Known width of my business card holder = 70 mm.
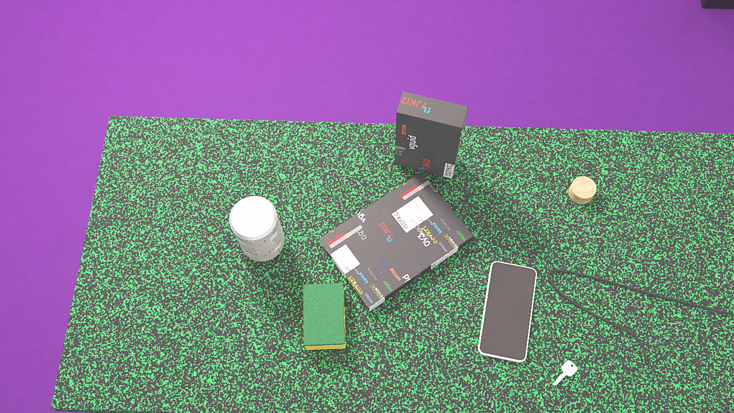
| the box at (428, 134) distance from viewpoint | 1160 mm. |
